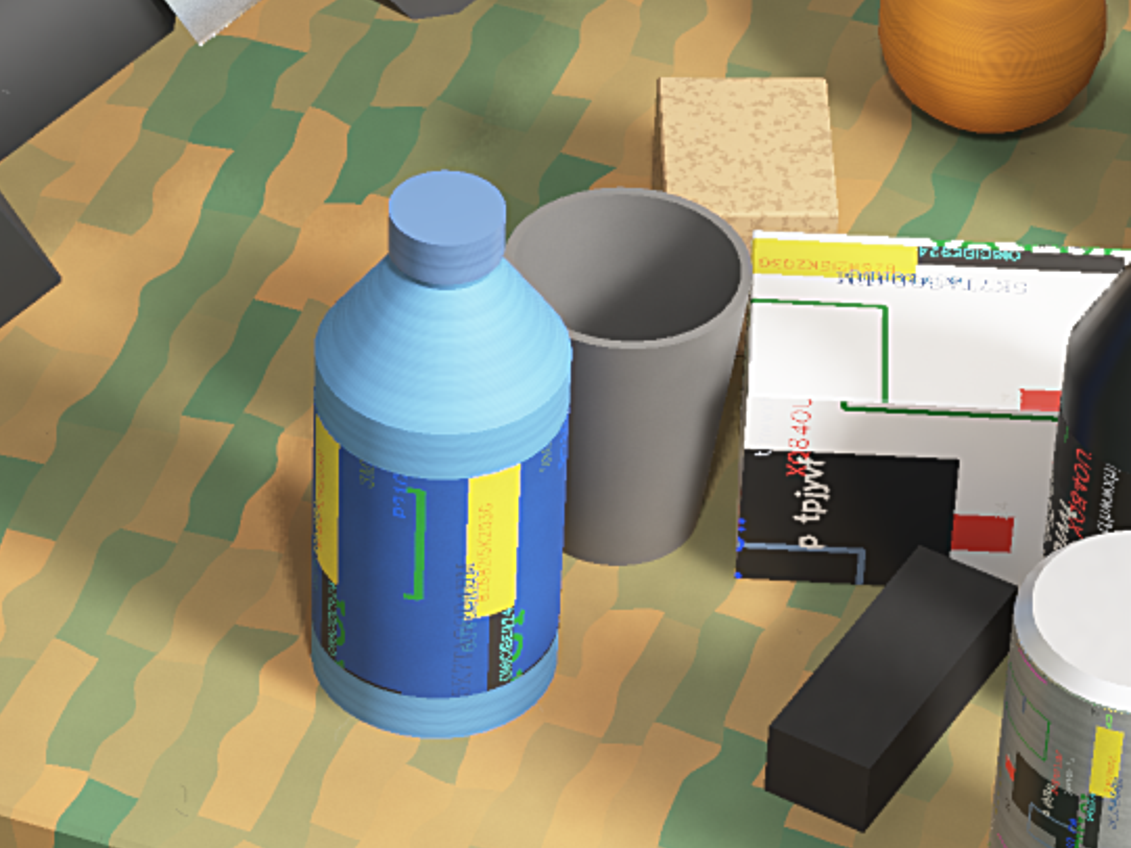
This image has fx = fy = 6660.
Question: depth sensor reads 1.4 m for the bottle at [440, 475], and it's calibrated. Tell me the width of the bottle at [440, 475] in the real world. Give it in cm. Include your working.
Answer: Depth ≈ 140.0 cm (from the question)
Edge pixels: (315, 453), (566, 457)
Size in pixels = √((566 - 315)² + (457 - 453)²) = 251 px
True size = depth · size in pixels / focal length = 140.0 · 251 / 6660 = 5.3 cm
